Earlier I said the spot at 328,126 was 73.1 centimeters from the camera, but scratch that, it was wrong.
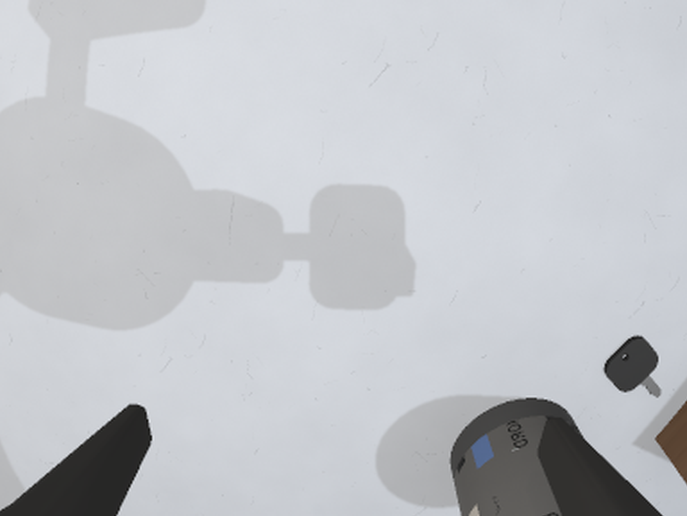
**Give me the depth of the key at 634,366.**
About 21.4 centimeters

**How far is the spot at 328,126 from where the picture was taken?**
About 18.3 centimeters

